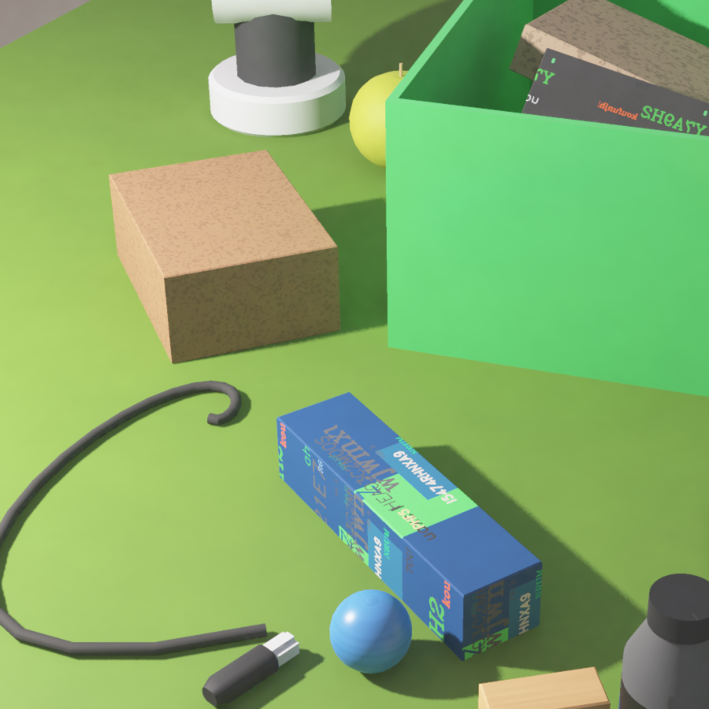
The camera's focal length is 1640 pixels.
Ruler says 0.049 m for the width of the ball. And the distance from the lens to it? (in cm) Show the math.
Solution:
True span = 4.9 cm (as stated)
Endpoints: (330, 631), (411, 631)
Span in pixels = 411 − 330 = 81 px
Distance from the camera = focal length × true span ÷ span in pixels = 1640 × 4.9 ÷ 81 = 99.2 cm
